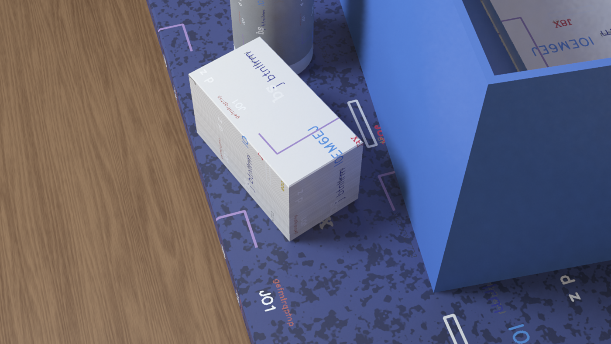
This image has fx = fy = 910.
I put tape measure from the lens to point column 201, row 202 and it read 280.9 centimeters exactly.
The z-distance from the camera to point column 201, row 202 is 280.9 centimeters.
